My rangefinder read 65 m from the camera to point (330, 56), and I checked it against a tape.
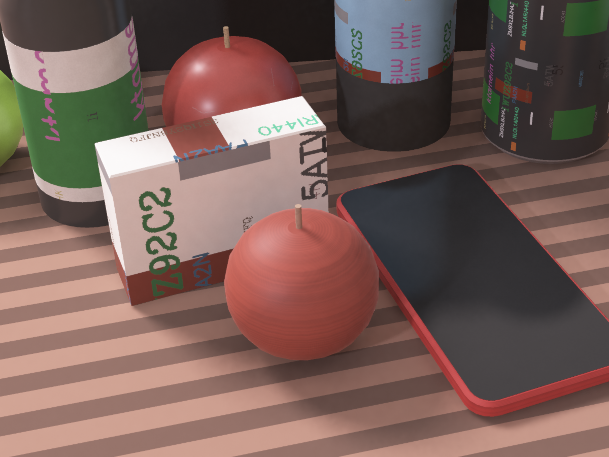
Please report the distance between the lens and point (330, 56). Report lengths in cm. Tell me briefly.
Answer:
That 65 m doesn't fit this picture. I'd estimate 65.2 centimetres.
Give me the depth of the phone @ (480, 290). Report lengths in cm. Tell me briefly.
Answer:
Estimated at 47.4 centimetres.
